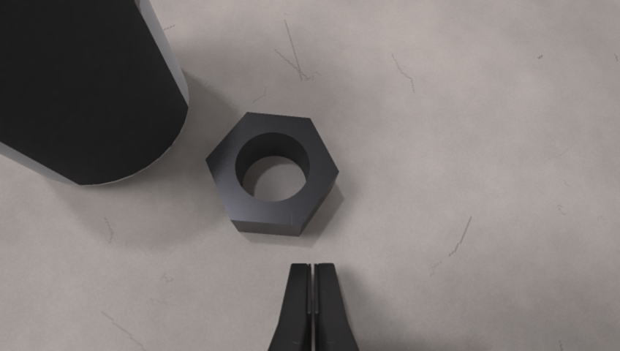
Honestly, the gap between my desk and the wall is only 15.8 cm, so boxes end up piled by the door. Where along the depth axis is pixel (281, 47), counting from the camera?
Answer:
about 15.2 cm
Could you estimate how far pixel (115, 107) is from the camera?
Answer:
about 9.2 cm
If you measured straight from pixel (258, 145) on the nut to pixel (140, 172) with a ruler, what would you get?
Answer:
about 4.7 cm
